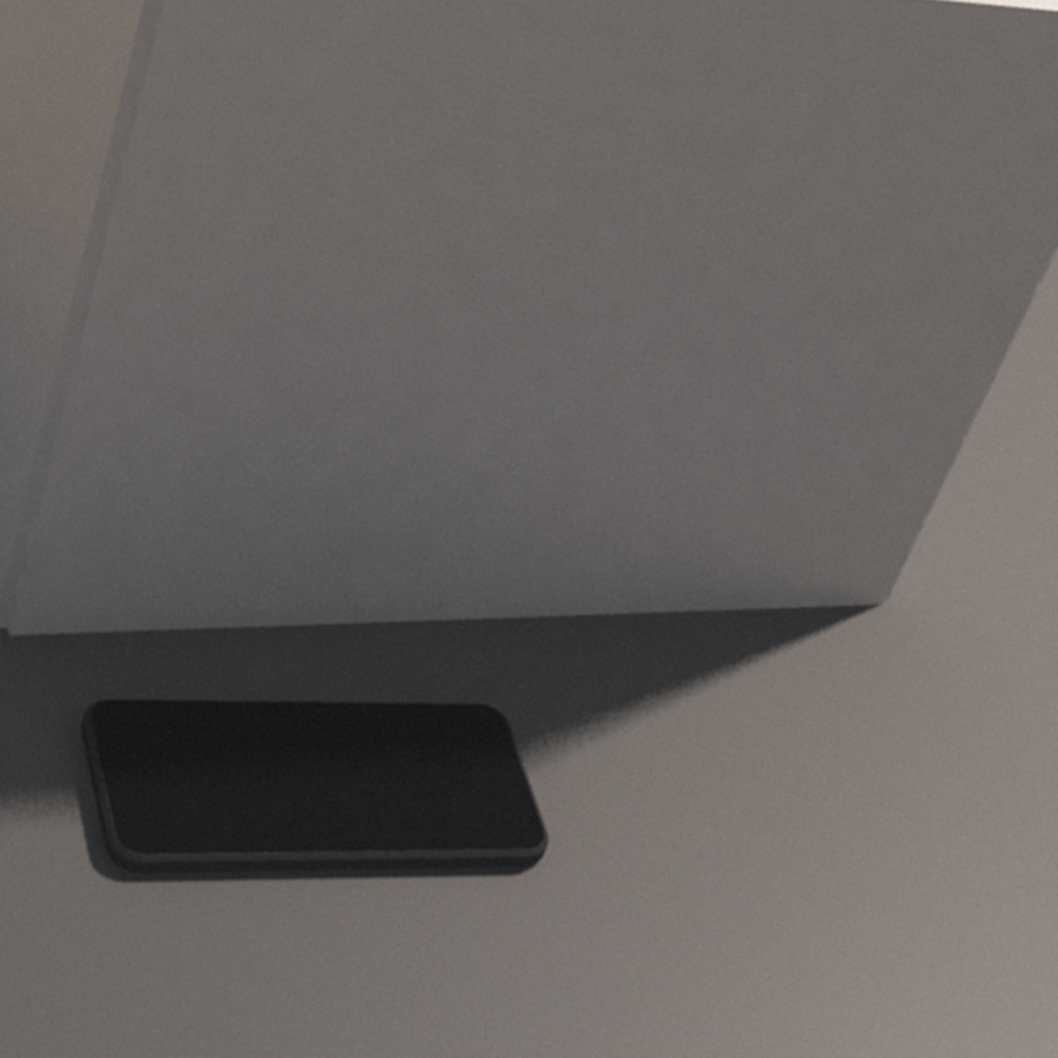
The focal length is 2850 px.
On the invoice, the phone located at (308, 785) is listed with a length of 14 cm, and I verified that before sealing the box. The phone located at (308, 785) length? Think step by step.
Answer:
Actual span ≈ 14.0 cm (as stated)
No estimate is needed, so the answer is 14.0 cm.
